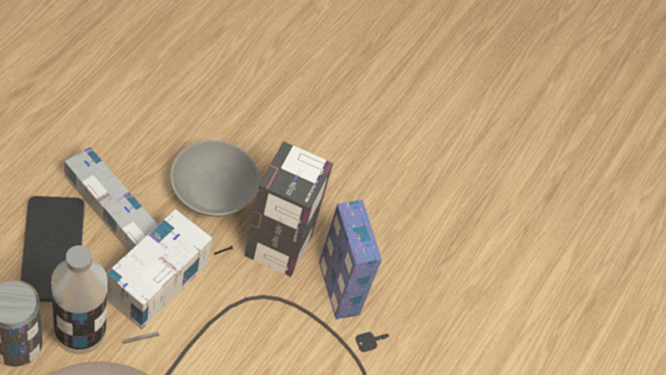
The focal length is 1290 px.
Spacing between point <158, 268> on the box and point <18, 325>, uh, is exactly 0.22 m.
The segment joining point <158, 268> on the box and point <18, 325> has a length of 0.22 m.
